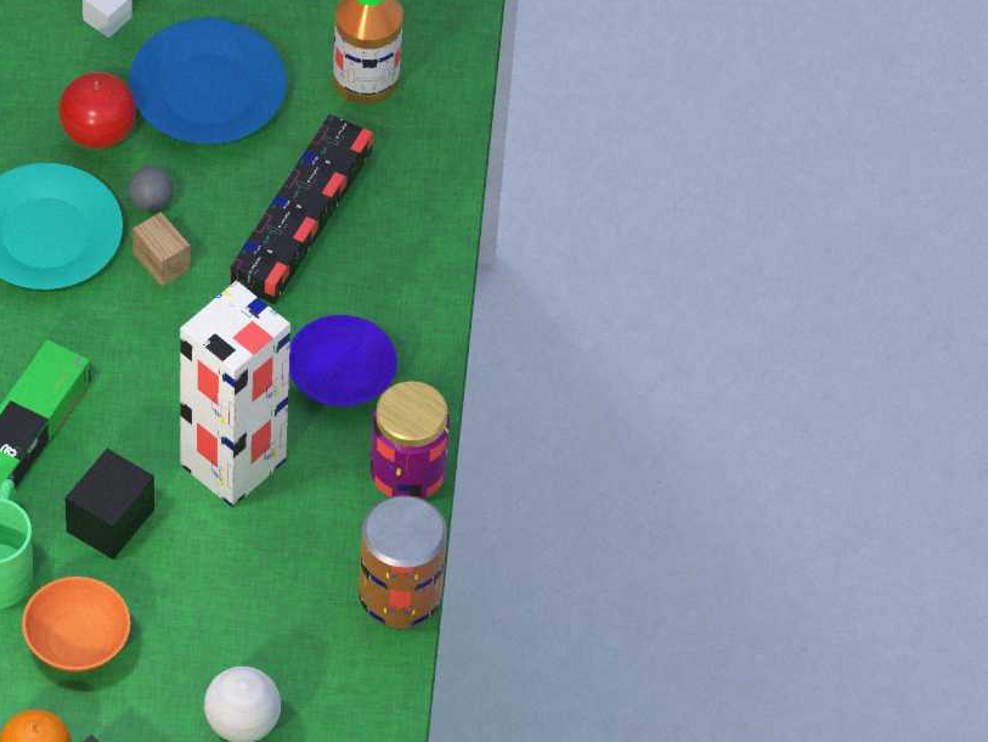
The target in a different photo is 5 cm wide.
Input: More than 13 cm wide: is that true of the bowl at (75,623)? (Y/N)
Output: N
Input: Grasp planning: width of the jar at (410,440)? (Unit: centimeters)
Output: Around 7 cm
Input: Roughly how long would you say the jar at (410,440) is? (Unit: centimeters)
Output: Around 11 cm
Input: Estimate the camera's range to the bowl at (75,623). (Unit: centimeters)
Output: Around 450 cm
